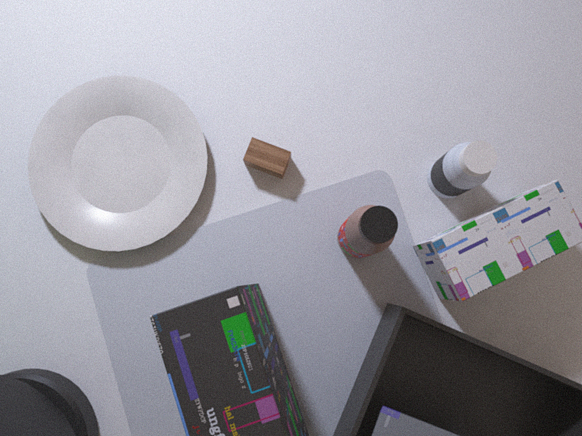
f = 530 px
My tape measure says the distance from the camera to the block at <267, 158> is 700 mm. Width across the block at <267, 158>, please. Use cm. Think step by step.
Distance ~ 70.0 cm (your figure)
Endpoints: (262, 170), (272, 144)
Apparent size = sqrt((272 - 262)**2 + (170 - 144)**2) = 28 px
True size = distance * apparent size / focal length = 70.0 * 28 / 530 = 3.7 cm
